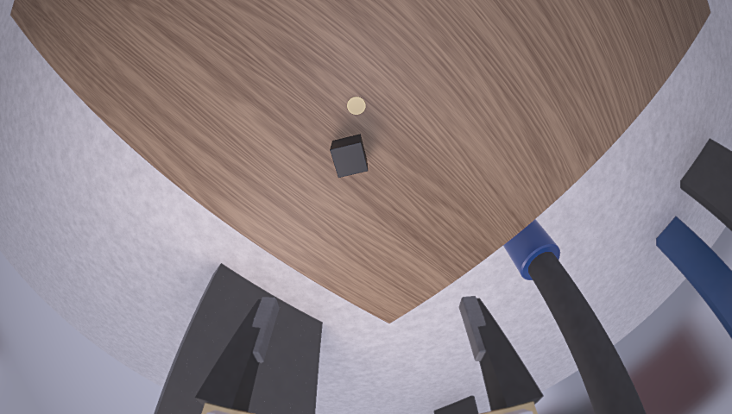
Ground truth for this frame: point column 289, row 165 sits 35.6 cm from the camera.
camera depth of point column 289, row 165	35.6 cm
